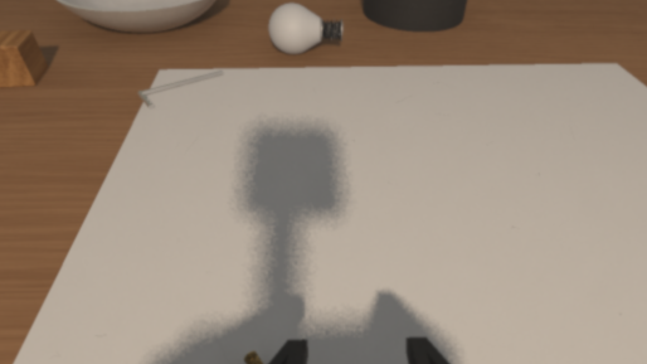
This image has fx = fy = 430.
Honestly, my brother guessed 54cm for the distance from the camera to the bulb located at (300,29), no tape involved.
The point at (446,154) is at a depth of 24.5cm.
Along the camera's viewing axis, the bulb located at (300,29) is 32.4cm out.
